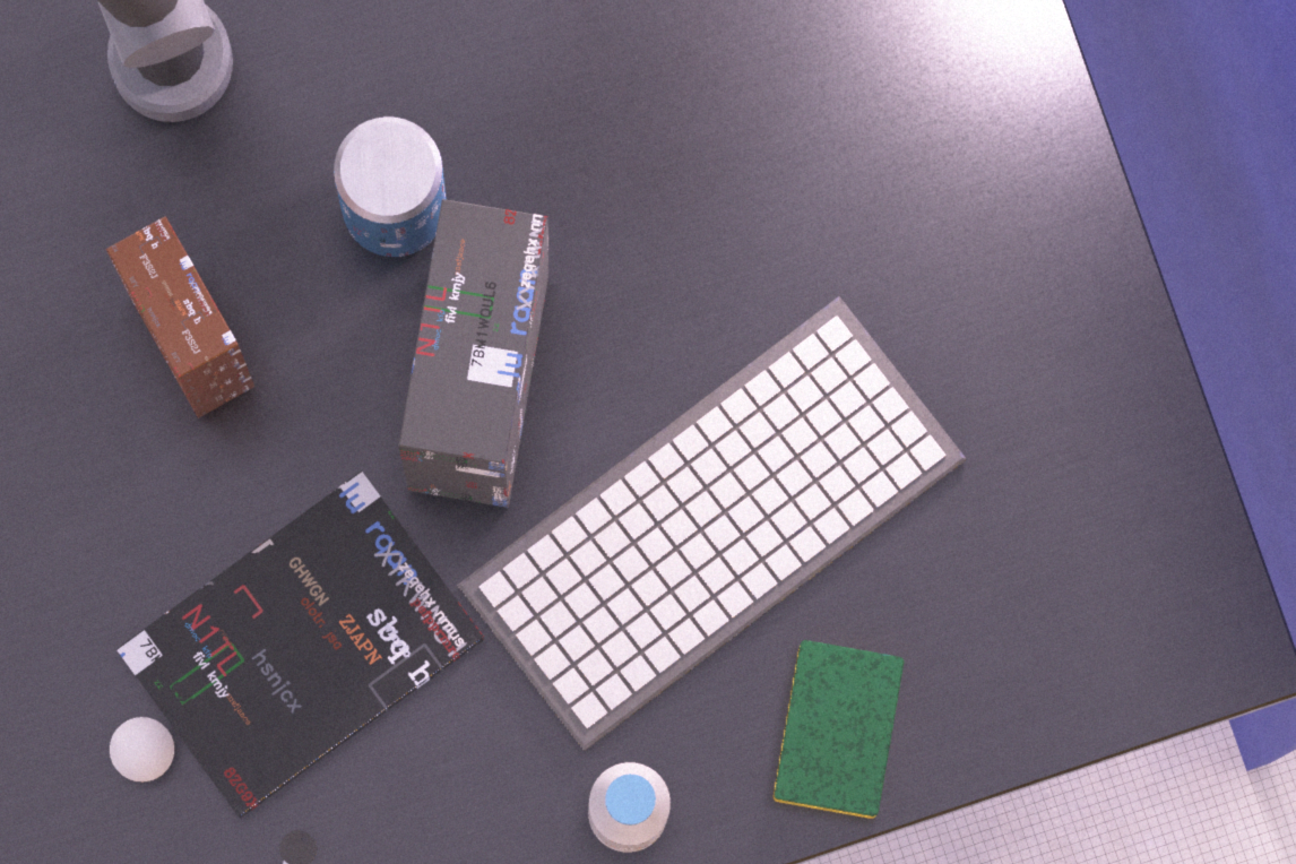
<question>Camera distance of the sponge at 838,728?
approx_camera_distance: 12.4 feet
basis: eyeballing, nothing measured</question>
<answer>Approximately 10 feet.</answer>
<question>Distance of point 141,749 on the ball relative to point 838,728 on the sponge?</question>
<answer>Approximately 1.4 feet.</answer>
